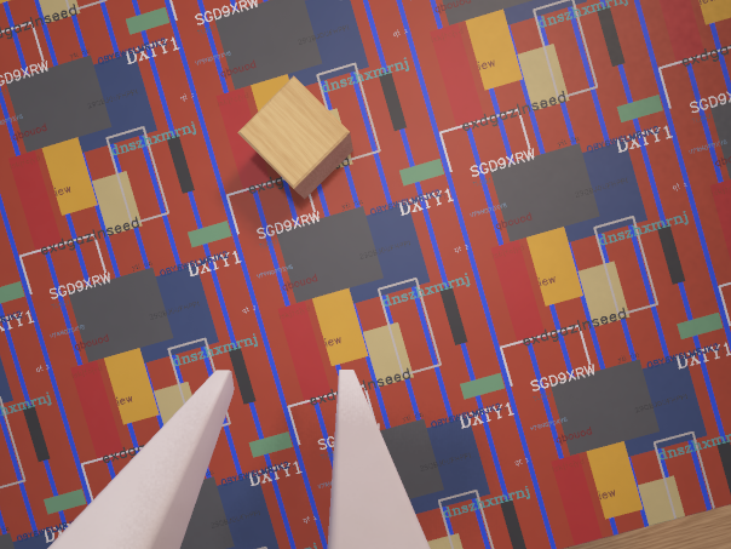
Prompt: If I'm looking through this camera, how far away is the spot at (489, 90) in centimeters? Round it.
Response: 31 centimetres

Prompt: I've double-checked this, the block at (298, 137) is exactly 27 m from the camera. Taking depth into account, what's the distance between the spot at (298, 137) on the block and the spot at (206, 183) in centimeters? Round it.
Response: 9 centimetres

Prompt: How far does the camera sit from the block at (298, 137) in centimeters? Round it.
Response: That 27 m doesn't fit this picture. I'd estimate 27 centimetres.

